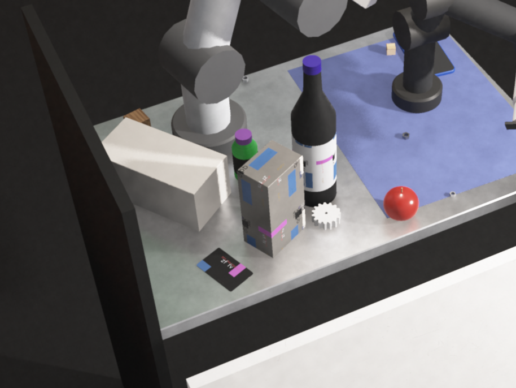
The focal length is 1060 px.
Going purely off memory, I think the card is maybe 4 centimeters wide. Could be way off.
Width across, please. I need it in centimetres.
5 centimeters

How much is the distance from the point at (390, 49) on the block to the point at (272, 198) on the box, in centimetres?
59 centimeters

